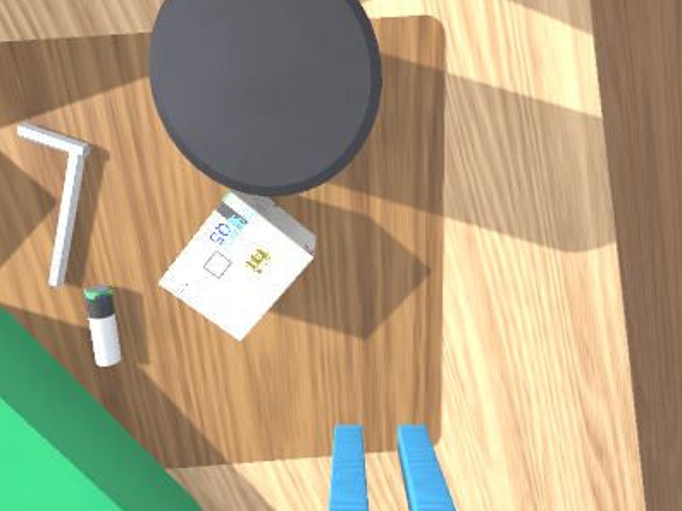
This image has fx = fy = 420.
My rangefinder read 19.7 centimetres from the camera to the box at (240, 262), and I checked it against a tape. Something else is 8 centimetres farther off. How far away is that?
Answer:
27.7 centimetres
